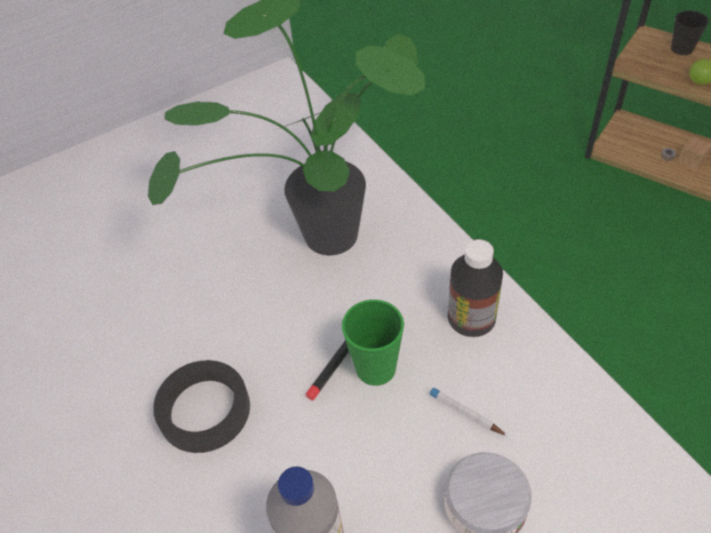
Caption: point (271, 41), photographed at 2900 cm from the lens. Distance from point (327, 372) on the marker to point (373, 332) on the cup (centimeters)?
7.1 cm
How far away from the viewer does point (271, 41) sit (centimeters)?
2900 cm can't be right. It looks like about 121.9 cm.
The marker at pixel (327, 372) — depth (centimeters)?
85 cm
